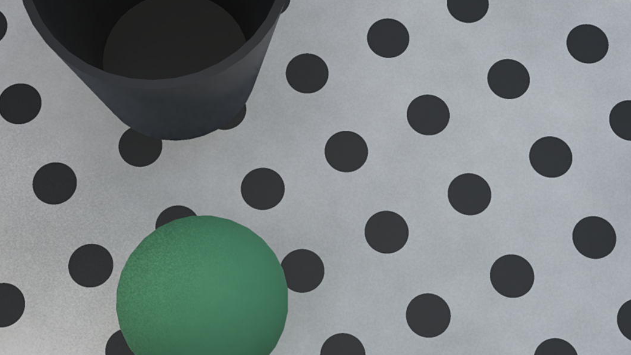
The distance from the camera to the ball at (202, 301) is 44.6cm.
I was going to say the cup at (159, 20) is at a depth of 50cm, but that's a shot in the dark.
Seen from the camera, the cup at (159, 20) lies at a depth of 52.8cm.
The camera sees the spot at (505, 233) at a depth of 51.2cm.
